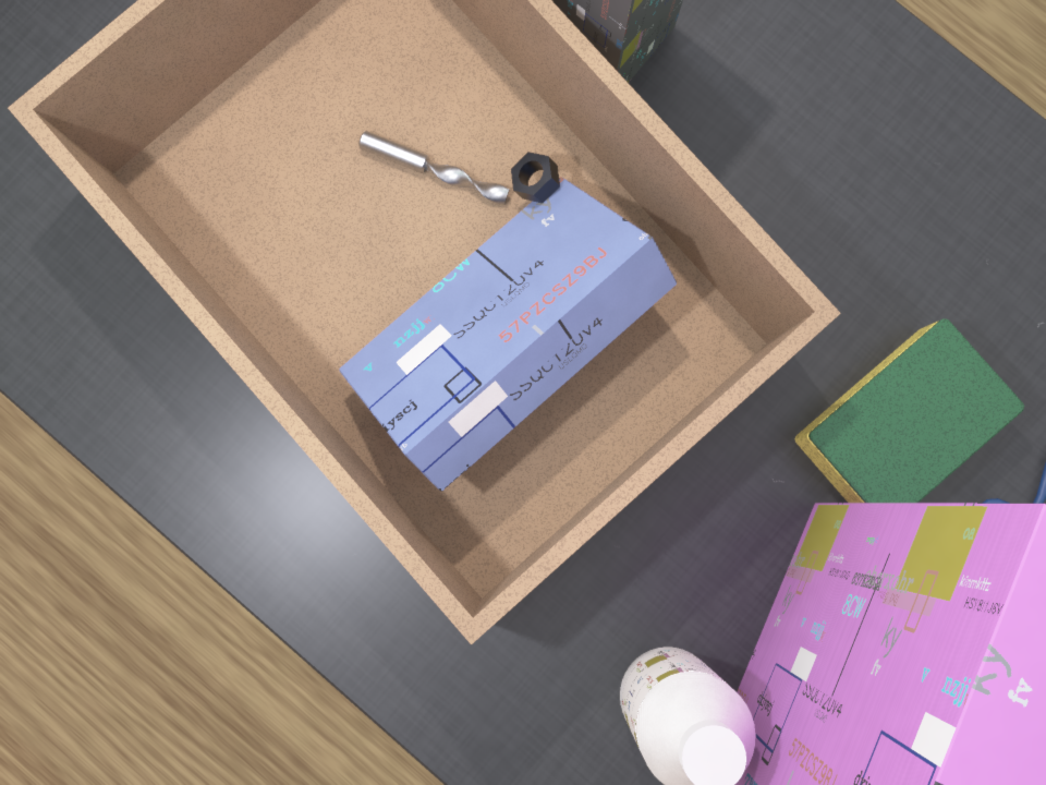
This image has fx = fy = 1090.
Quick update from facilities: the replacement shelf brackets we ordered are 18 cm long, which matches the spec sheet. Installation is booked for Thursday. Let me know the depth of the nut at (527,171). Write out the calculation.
Real span ≈ 2.9 cm
Edges: (518, 194), (552, 160)
Apparent span = √((552 − 518)² + (194 − 160)²) = 48 px
Depth = focal length × real span ÷ apparent span = 1090 × 2.9 ÷ 48 = 65.9 cm
